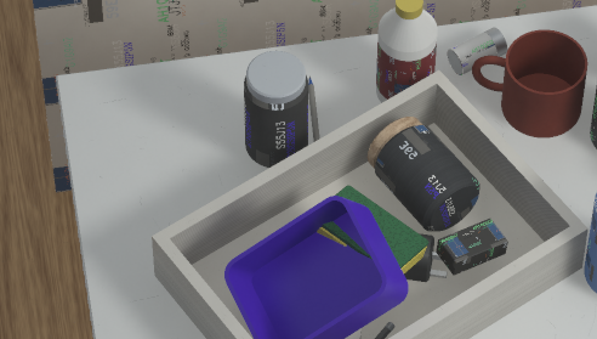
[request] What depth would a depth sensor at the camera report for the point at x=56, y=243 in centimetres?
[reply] 380 cm
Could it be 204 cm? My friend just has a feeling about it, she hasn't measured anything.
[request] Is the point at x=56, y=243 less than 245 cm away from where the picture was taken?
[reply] no
